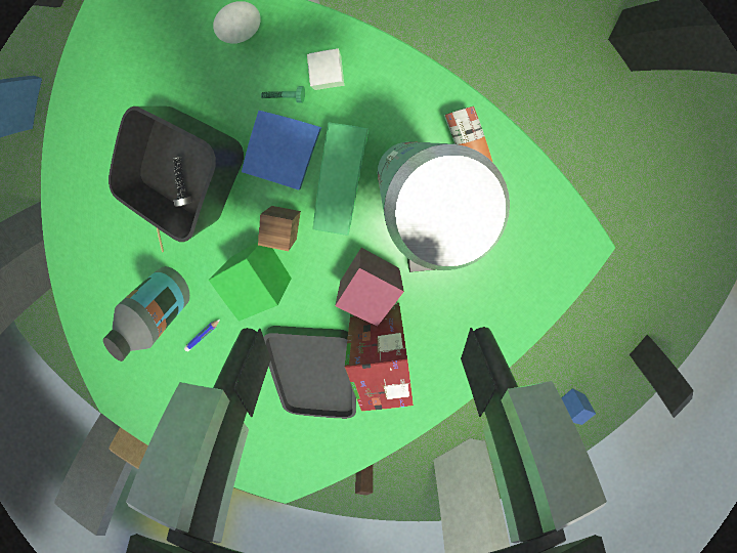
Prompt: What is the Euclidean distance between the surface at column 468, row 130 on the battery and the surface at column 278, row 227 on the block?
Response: Roughly 16.9 cm

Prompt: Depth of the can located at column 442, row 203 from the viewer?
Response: Roughly 9.5 cm

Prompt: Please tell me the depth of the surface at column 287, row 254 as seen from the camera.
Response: Roughly 25.3 cm

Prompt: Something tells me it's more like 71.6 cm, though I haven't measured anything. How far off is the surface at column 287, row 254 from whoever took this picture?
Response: Roughly 25.3 cm

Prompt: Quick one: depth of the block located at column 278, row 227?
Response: Roughly 21 cm

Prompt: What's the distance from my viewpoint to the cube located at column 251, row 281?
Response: Roughly 21.1 cm

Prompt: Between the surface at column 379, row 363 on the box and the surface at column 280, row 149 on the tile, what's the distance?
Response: Roughly 19.4 cm

